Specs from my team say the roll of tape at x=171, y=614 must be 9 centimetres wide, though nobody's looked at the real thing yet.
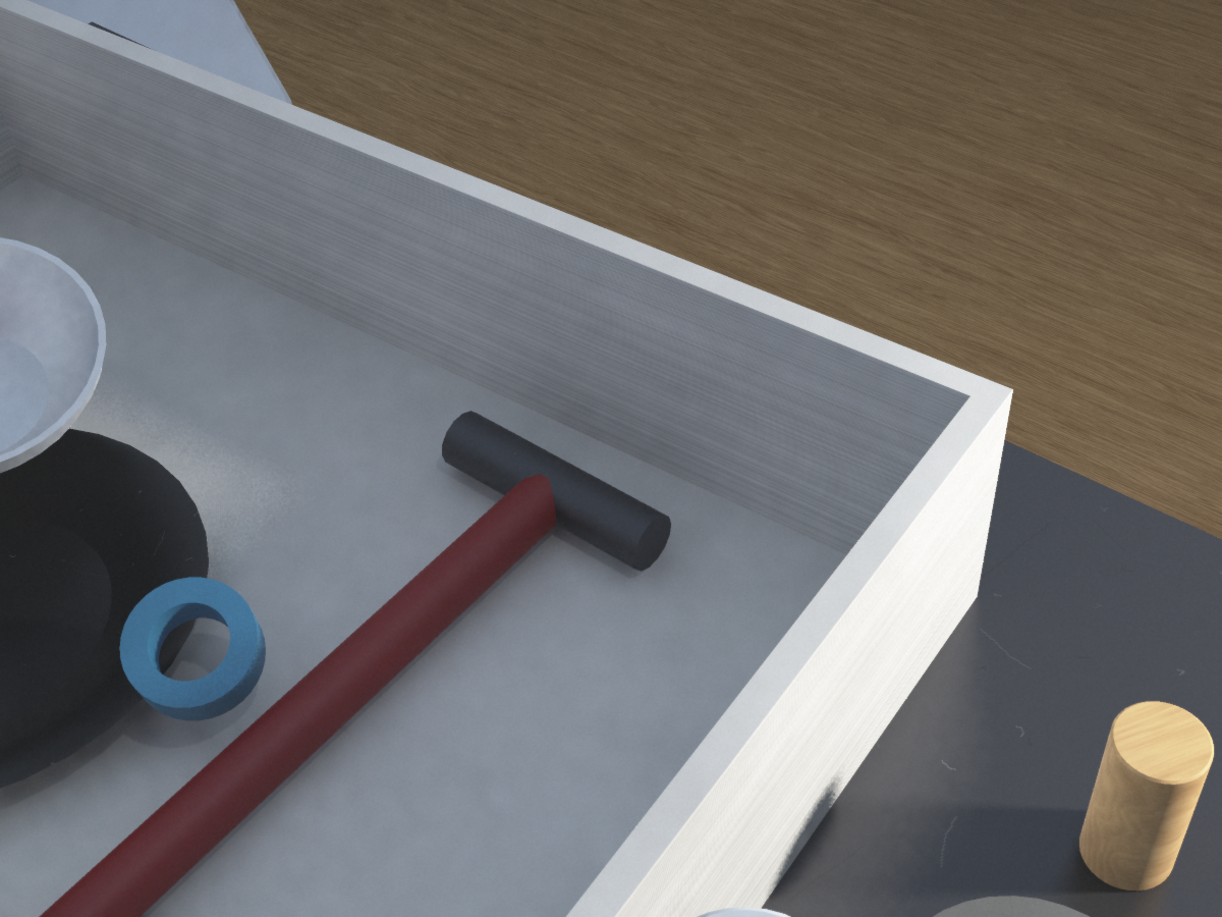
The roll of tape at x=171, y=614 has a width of 5.2 centimetres.
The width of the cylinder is 3.3 centimetres.
